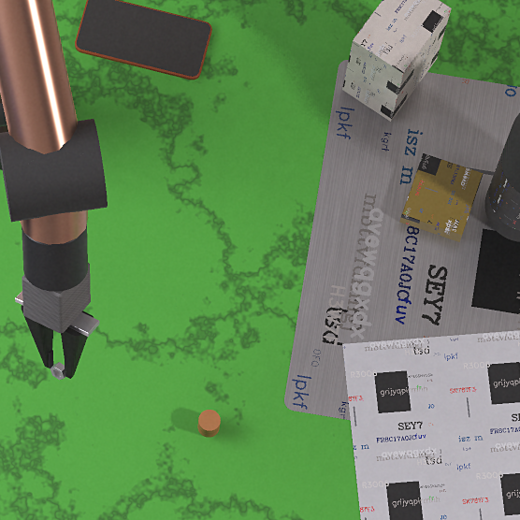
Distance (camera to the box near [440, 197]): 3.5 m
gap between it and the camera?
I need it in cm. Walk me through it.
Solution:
Distance from the camera = 350.0 cm (as stated)
There's nothing to calculate: the depth is 350.0 cm.
